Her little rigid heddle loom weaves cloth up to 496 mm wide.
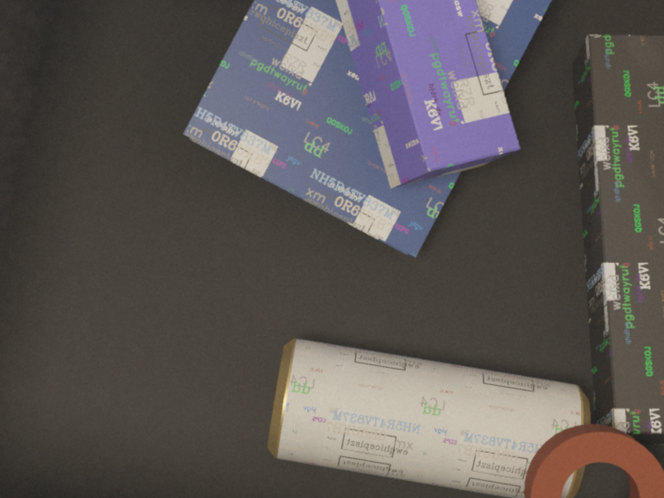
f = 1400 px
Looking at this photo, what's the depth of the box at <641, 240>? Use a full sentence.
The z-distance from the camera to the box at <641, 240> is 636 mm.
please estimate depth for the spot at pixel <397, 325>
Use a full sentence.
The z-distance from the camera to the spot at pixel <397, 325> is 657 mm.
